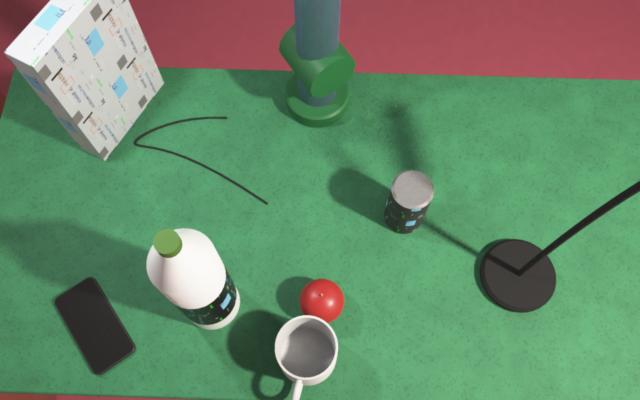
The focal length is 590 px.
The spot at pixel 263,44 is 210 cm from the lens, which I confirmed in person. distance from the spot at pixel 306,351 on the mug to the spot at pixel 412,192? 31.4 cm
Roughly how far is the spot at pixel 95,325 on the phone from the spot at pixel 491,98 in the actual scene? I get 84.4 cm.
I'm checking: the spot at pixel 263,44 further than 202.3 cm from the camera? Yes.
